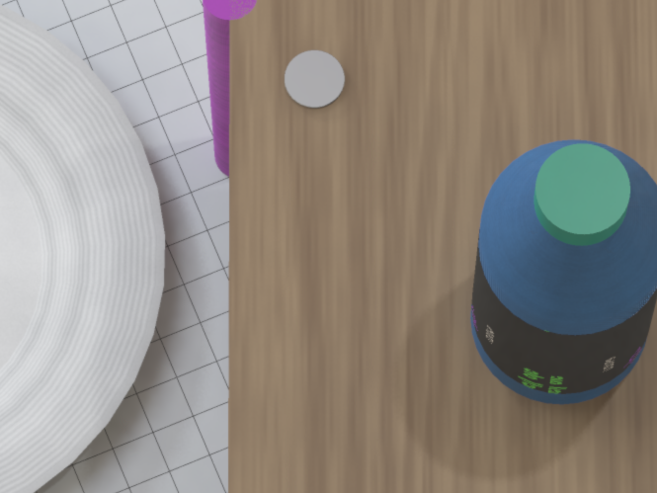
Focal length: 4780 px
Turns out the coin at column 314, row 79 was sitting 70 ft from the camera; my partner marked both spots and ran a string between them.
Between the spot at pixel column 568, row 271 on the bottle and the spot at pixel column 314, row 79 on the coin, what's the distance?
About 0.6 ft

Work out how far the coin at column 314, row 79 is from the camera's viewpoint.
Roughly 5.5 ft. The 70 ft figure must have the wrong number or unit.

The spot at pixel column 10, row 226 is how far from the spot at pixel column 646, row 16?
About 1 ft

